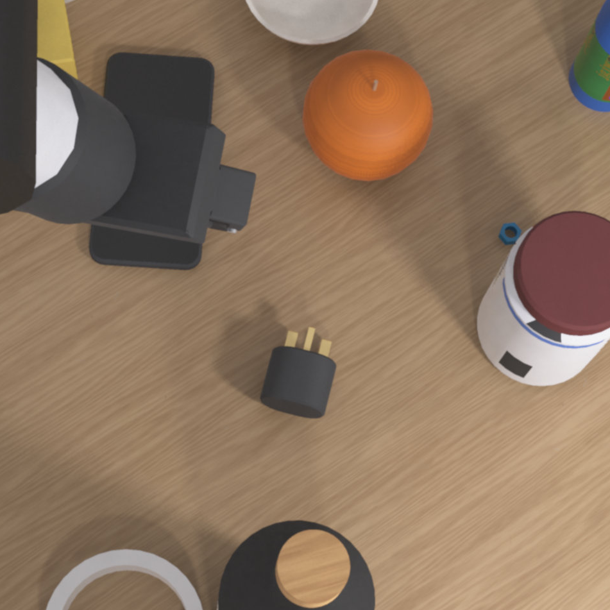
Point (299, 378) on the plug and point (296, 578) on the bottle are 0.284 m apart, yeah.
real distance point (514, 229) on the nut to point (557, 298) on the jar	0.134 m
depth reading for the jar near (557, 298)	0.78 m
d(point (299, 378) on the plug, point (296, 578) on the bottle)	0.284 m
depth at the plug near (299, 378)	0.839 m
